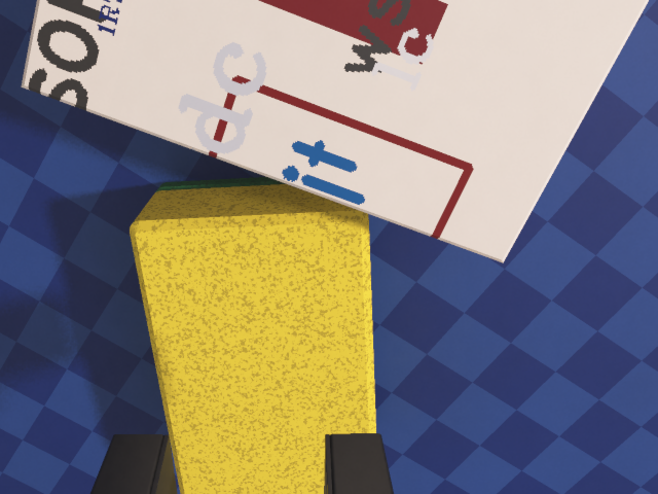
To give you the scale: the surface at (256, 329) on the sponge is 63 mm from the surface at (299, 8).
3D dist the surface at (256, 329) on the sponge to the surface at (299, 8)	63 mm.
